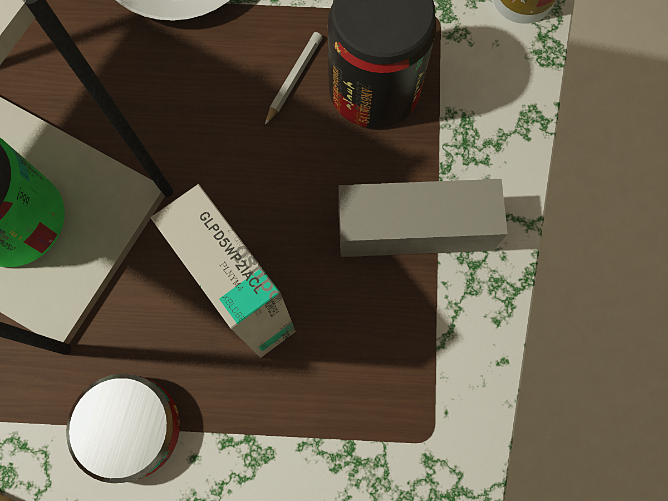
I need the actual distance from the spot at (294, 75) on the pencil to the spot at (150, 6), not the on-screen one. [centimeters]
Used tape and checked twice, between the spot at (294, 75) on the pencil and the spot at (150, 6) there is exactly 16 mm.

About 15.5 cm, going by the photo. Is 16 mm a typo?

